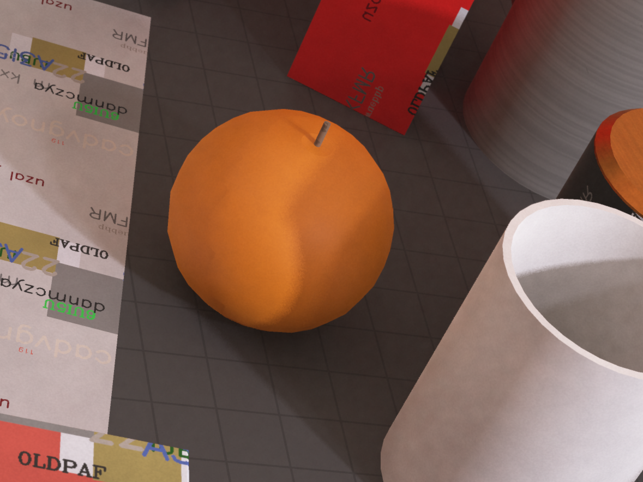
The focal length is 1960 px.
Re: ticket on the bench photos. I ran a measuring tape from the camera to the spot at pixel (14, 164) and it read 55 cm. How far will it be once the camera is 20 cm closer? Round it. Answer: 35 cm
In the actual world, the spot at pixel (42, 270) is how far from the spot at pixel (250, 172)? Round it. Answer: 7 cm
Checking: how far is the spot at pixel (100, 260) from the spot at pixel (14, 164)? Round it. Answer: 4 cm
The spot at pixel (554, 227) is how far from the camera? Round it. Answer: 50 cm
